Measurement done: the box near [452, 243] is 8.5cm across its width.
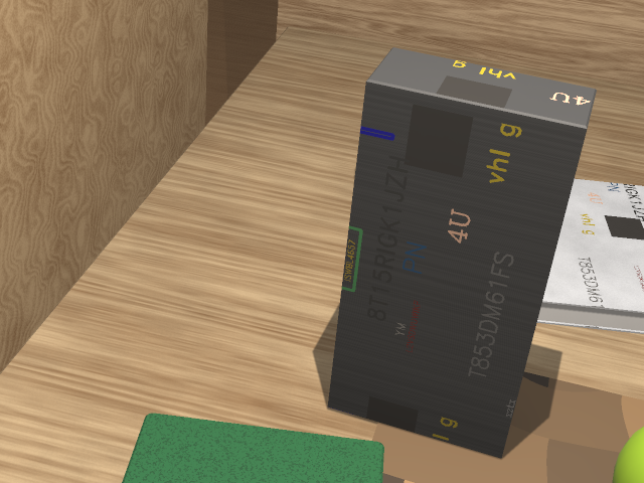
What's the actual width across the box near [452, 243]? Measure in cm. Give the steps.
Physical span = 8.5 cm (given)
There's nothing to calculate: the width is 8.5 cm.
